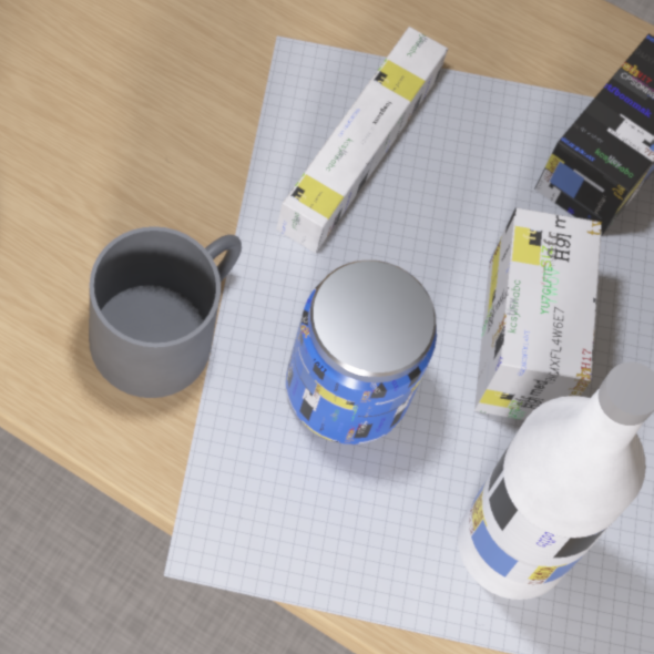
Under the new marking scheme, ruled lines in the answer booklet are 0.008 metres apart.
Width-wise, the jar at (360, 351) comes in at 0.085 metres.
